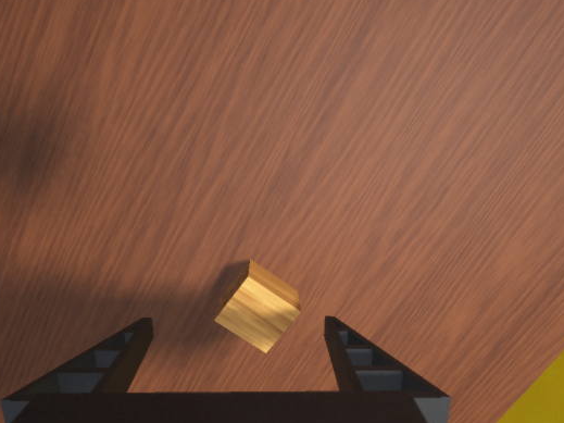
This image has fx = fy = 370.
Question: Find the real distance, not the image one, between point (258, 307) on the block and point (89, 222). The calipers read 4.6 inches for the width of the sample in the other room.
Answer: Around 3.5 inches, point to point.

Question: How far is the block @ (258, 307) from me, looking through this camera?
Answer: I'd estimate 6.4 inches.

